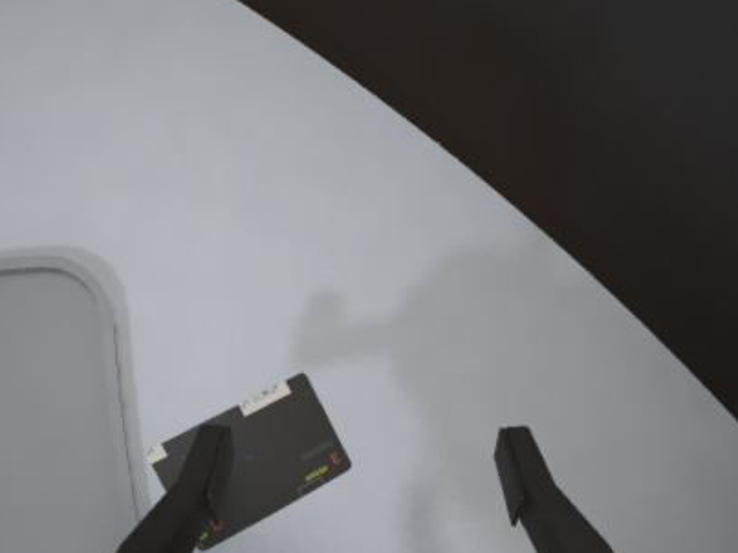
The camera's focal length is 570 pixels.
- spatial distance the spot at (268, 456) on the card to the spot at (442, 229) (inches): 6
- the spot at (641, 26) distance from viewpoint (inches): 12
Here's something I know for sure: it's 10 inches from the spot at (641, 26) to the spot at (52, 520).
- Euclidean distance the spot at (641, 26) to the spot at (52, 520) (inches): 10
